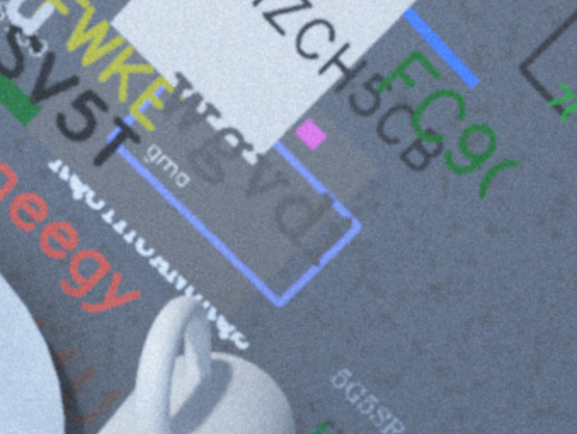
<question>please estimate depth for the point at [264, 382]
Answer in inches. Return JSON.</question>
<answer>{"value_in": 10.1}</answer>
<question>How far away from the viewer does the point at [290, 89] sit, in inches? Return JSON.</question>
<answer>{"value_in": 9.8}</answer>
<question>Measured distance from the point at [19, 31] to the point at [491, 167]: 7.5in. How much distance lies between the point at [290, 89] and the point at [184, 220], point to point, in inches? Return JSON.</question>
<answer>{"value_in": 2.6}</answer>
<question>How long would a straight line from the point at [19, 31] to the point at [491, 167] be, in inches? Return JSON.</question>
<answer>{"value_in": 7.5}</answer>
